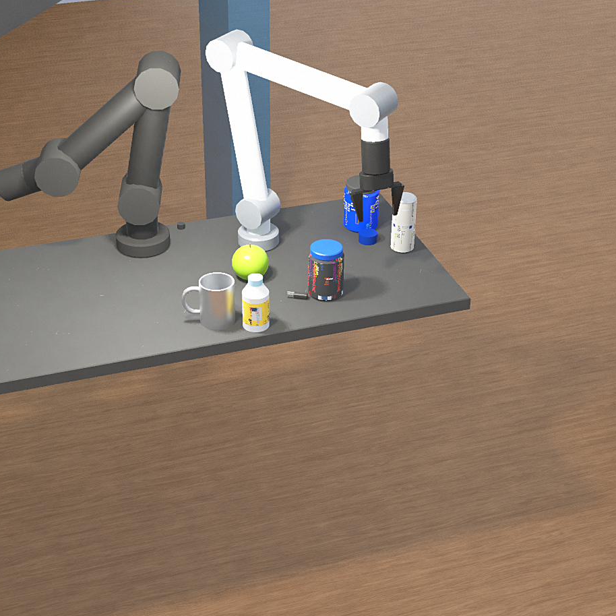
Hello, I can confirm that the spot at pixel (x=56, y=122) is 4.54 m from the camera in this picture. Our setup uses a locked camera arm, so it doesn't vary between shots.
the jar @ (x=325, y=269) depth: 2.15 m
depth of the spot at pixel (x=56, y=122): 4.54 m
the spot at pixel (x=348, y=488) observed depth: 2.83 m
